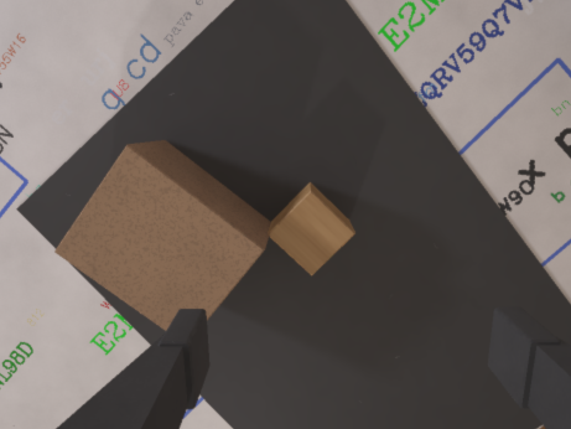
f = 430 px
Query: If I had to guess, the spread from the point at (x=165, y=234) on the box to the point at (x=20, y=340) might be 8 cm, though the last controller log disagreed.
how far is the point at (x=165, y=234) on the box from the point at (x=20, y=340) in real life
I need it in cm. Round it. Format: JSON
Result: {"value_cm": 19}
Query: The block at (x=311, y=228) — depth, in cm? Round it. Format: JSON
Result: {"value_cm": 27}
